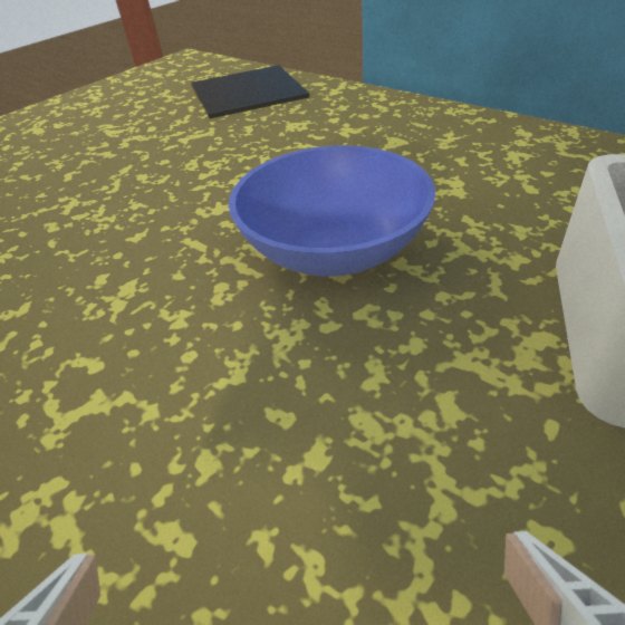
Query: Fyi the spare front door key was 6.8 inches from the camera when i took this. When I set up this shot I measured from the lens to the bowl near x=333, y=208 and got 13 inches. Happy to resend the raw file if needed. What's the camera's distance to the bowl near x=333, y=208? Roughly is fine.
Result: 13 inches
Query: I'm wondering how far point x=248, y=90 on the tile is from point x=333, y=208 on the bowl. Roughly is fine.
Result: about 10 inches
